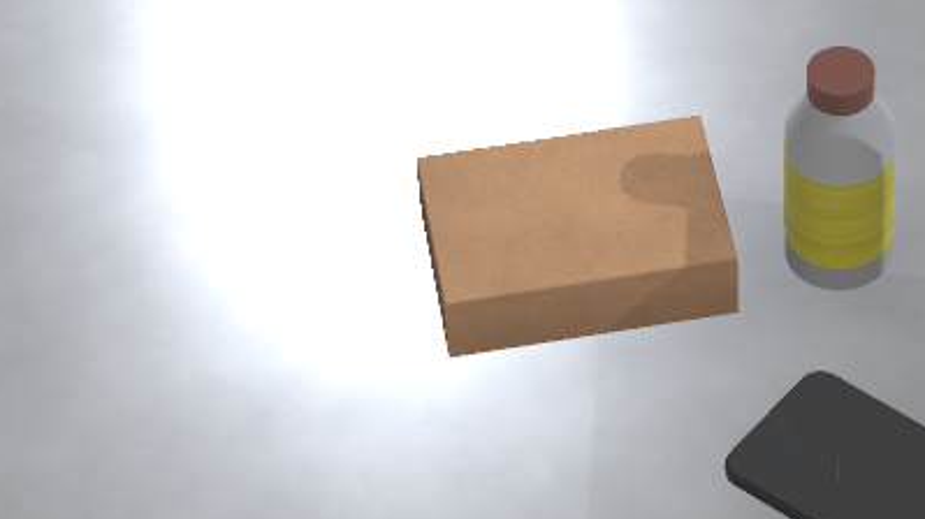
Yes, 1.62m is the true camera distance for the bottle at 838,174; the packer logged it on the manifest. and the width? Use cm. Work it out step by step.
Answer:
Distance from the camera = 162.0 cm (given)
Endpoints: (784, 167), (893, 167)
Apparent span = 893 - 784 = 109 px
Focal length: about 4140 px
True span = distance from the camera * apparent span / focal length = 162.0 * 109 / 4140 = 4.3 cm
